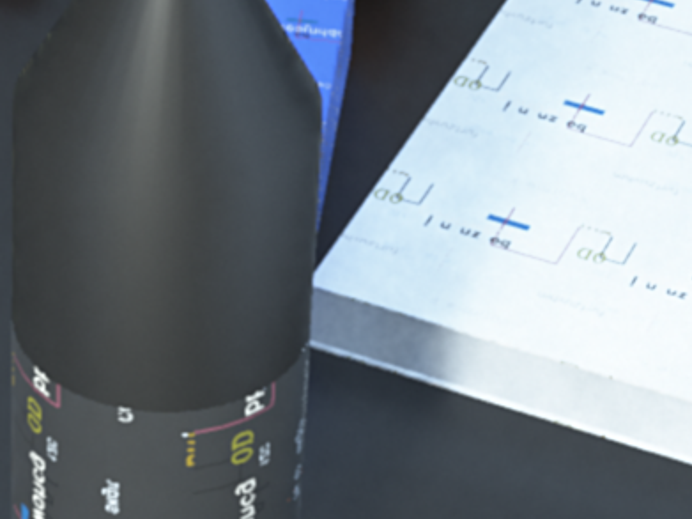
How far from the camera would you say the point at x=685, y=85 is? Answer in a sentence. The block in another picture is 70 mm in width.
It's about 1564 mm away.
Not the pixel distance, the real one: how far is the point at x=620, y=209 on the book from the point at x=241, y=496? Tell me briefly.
Looks like 310 mm.
